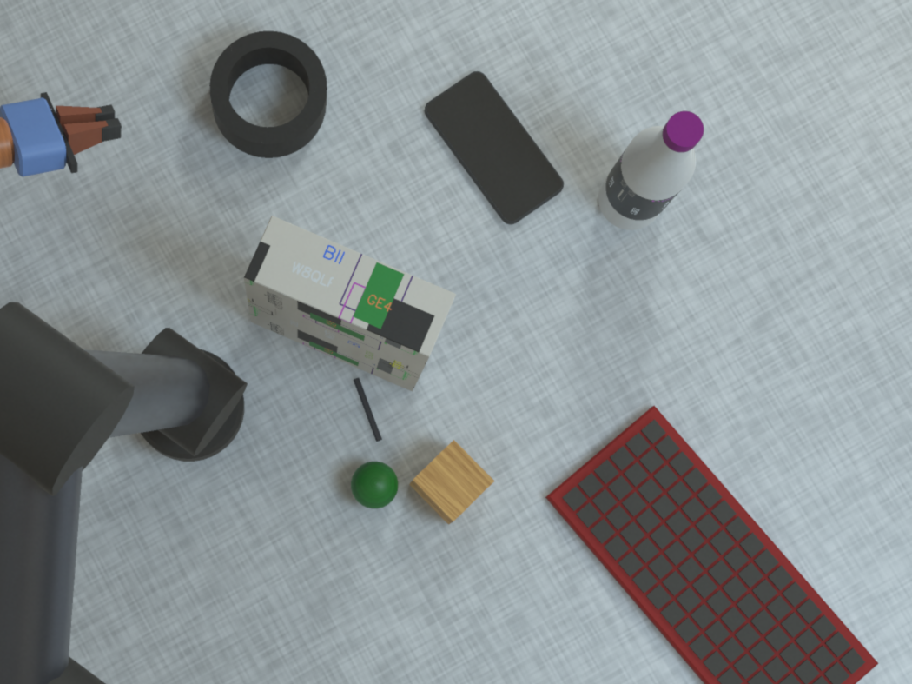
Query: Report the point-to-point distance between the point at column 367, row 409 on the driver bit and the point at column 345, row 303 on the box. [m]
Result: 0.22 m.
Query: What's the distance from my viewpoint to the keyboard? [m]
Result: 1.52 m.
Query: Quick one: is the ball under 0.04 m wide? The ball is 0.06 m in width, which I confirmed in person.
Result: No.
